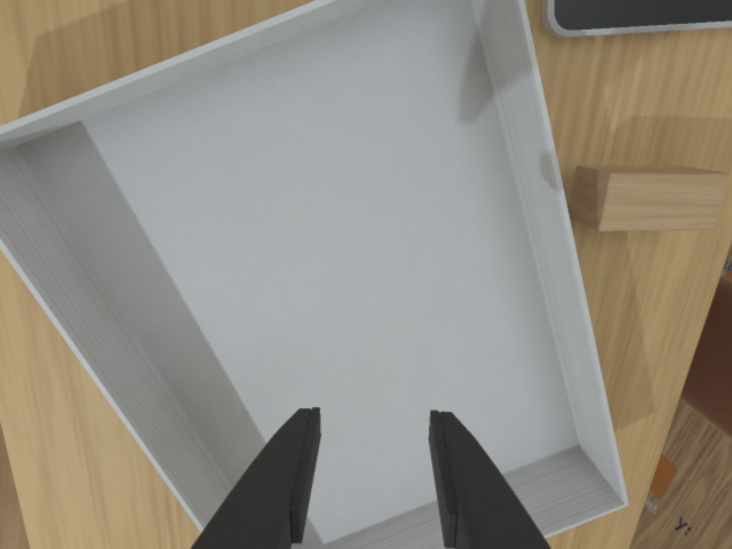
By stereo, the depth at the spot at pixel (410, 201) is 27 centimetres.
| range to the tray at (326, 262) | 28 centimetres |
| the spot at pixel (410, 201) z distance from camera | 27 centimetres |
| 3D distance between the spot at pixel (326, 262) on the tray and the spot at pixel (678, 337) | 26 centimetres |
